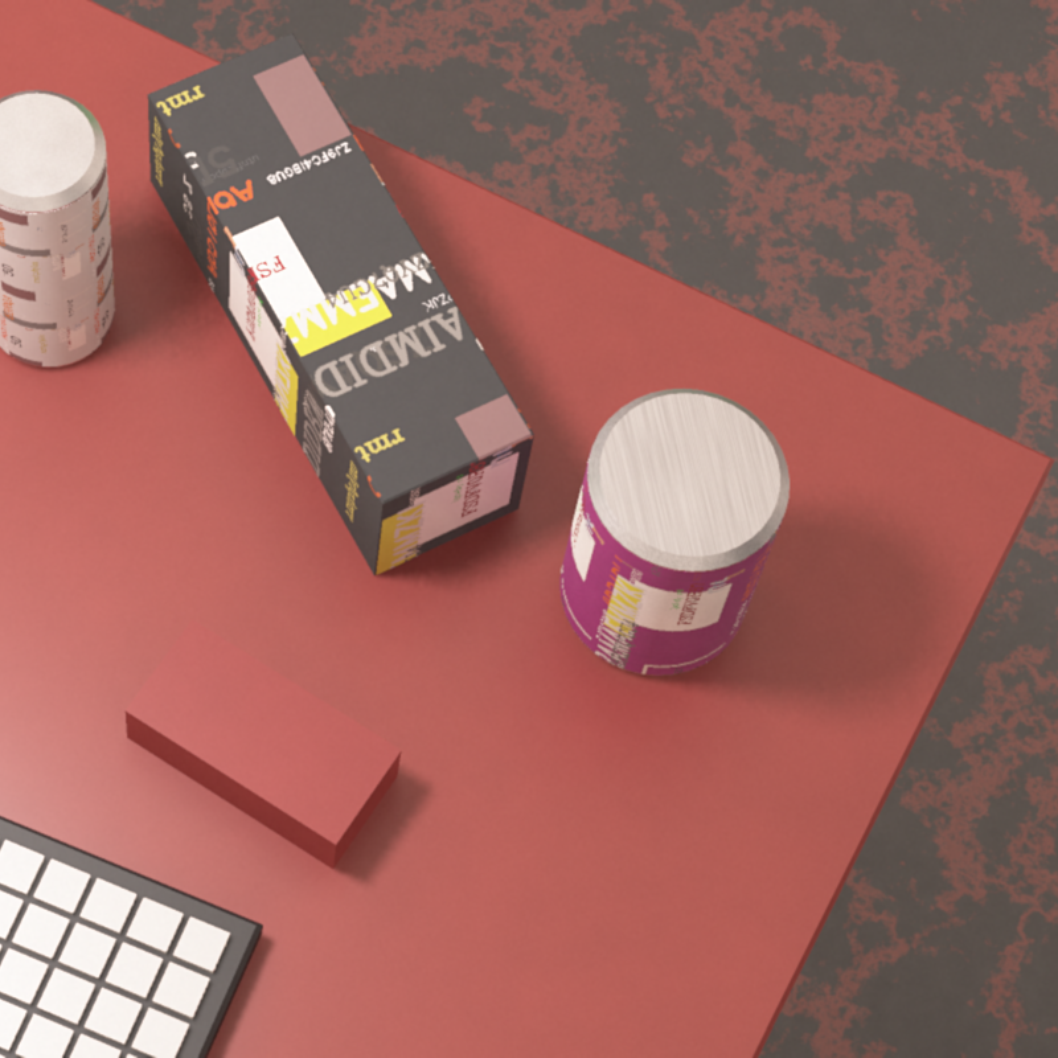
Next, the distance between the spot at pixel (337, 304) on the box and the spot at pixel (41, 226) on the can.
approximately 0.12 metres
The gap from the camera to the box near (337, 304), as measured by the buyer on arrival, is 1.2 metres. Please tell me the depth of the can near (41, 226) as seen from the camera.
approximately 1.16 metres
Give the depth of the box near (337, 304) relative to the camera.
1.2 metres
